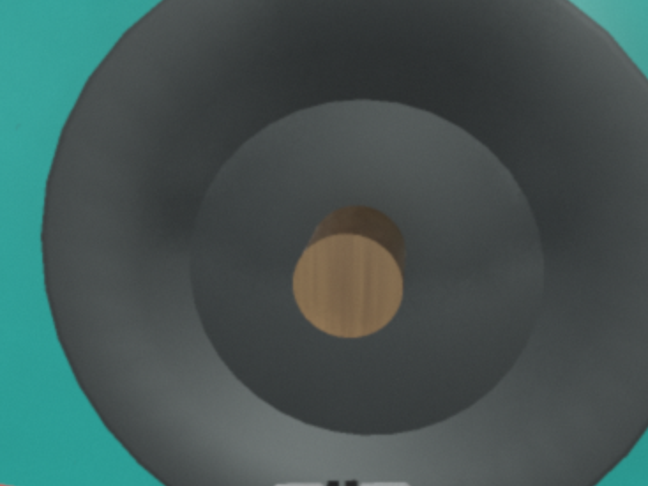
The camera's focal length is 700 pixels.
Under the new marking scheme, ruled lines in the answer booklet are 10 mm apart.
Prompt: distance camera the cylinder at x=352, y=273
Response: approx. 244 mm

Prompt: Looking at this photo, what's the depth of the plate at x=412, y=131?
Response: approx. 268 mm

